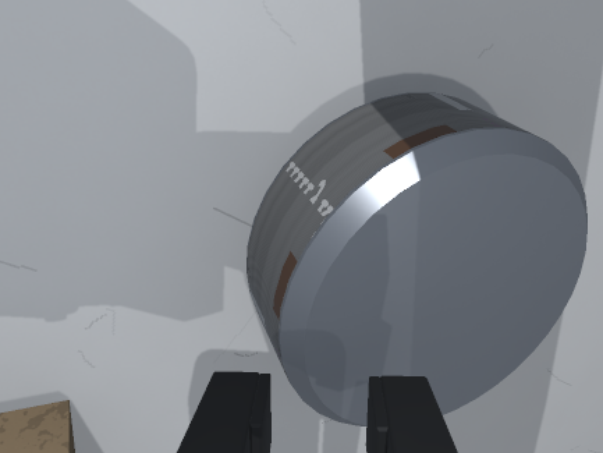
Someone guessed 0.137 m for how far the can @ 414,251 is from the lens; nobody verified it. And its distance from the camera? 0.11 m.
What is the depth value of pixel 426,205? 0.105 m.
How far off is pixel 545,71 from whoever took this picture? 0.144 m.
